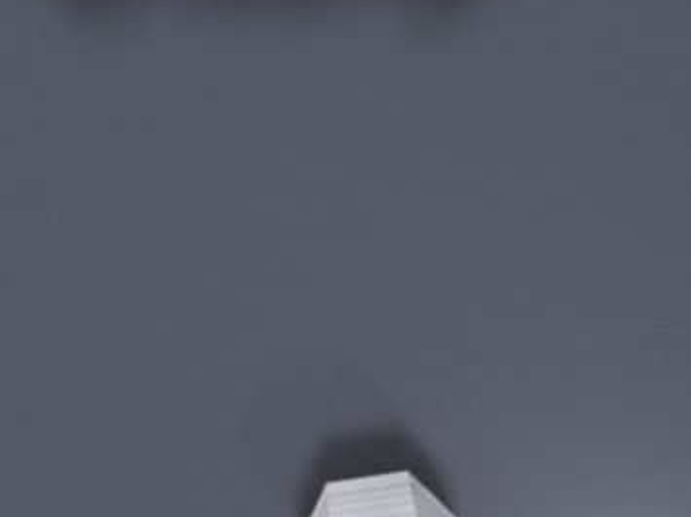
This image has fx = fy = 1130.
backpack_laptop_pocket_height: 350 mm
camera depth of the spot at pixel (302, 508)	259 mm
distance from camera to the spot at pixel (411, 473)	256 mm
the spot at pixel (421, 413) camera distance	248 mm
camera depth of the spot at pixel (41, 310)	230 mm
